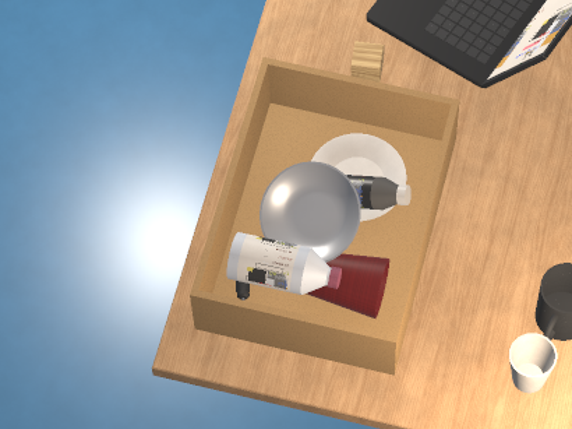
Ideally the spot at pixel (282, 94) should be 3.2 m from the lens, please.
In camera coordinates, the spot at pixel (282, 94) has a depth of 3.4 m.
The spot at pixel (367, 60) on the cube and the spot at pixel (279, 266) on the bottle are 0.43 m apart.
